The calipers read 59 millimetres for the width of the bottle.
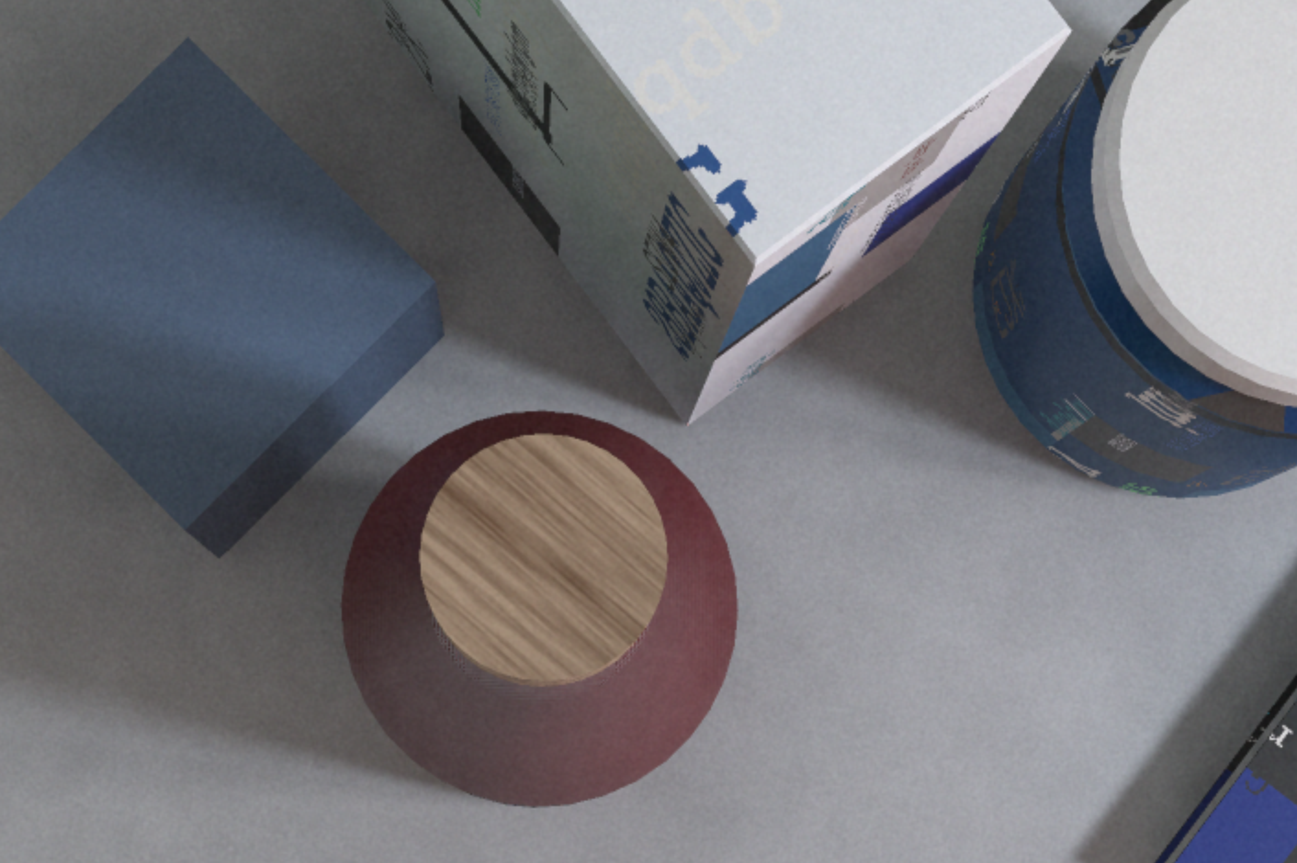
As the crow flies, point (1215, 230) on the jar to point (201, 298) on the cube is 178 millimetres.
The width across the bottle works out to 59 millimetres.
